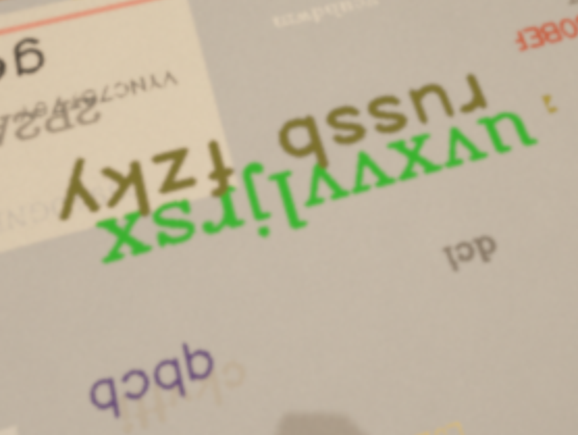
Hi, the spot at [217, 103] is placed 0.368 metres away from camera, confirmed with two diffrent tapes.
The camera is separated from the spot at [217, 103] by 0.368 metres.
